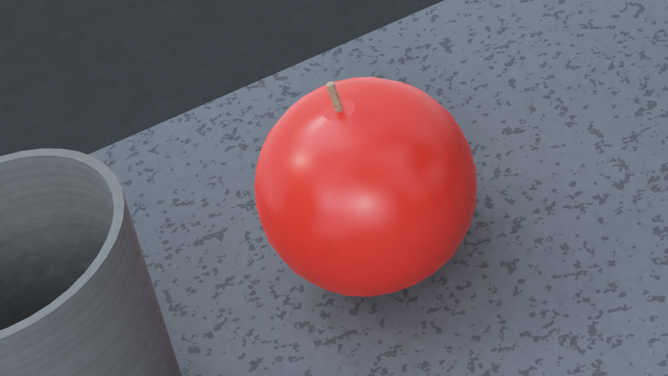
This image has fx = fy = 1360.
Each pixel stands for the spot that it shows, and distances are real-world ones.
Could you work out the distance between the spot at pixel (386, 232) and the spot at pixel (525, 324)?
Somewhere around 0.05 m.
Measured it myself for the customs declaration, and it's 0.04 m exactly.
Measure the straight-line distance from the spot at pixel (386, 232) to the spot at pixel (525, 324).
0.04 m
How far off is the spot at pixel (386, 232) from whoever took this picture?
0.3 m.
